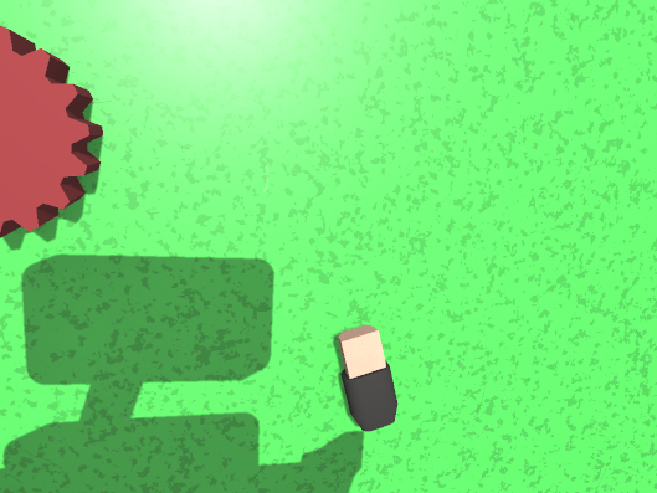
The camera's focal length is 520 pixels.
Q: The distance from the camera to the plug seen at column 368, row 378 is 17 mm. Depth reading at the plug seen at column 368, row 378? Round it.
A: Roughly 17 centimeters. The 17 mm figure must have the wrong number or unit.
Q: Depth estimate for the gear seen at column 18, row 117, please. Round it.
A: 12 centimeters
